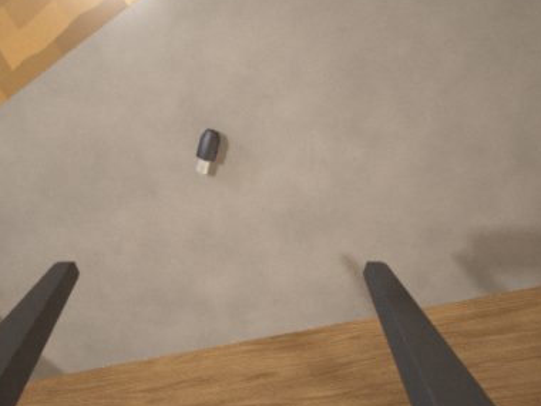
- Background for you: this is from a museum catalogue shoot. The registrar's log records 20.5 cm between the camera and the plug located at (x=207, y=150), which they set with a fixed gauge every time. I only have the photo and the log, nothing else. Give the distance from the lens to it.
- 20.5 cm.
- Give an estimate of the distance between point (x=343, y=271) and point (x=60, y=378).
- 149.5 cm.
